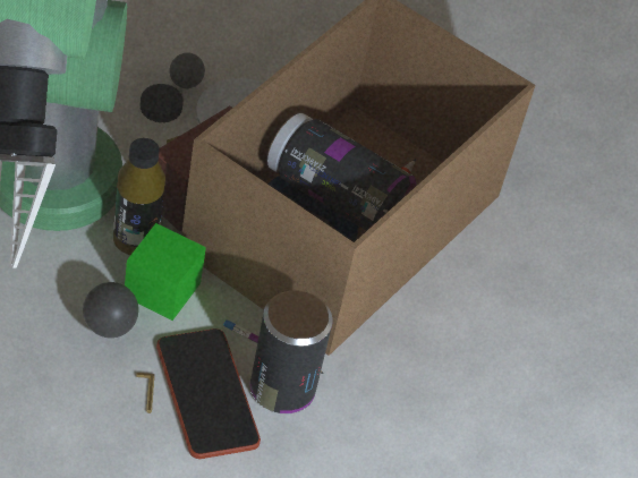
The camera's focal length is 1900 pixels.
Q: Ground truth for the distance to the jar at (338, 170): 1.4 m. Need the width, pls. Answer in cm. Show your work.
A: Distance from the camera ≈ 140.0 cm (your figure)
Endpoints: (320, 202), (356, 142)
Span in the image = √((356 - 320)² + (202 - 142)²) = 70 px
Actual span = distance from the camera × span in the image / focal length = 140.0 × 70 / 1900 = 5.2 cm
